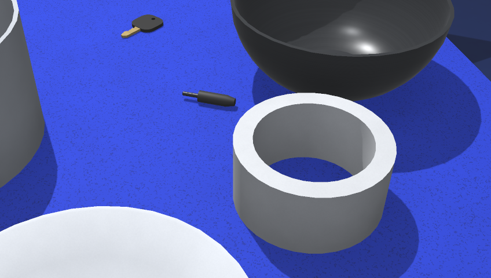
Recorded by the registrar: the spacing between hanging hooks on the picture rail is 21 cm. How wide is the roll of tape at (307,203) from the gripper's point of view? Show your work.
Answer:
Depth: about 34.8 cm
Edge pixels: (233, 173), (391, 173)
Apparent span = 391 - 233 = 158 px
Focal length: about 580 px
Actual span = depth * apparent span / focal length = 34.8 * 158 / 580 = 9.5 cm
